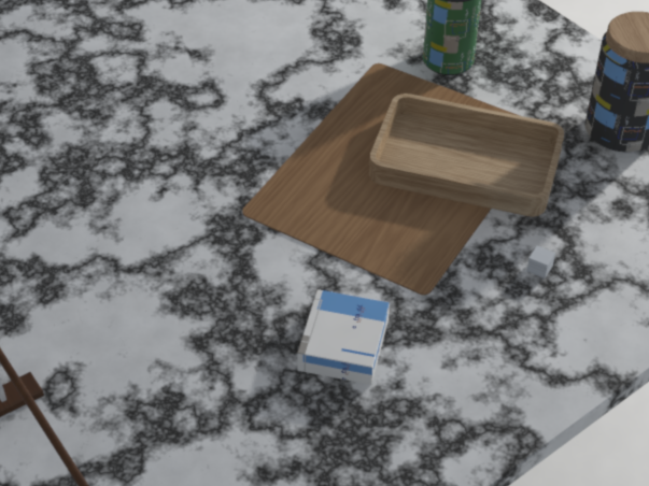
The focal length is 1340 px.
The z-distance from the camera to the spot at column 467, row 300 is 1.45 m.
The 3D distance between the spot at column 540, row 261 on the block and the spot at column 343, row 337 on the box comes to 0.24 m.
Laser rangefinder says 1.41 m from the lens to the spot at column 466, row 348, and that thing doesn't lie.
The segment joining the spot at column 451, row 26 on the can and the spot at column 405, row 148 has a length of 0.17 m.
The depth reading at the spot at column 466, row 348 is 1.41 m.
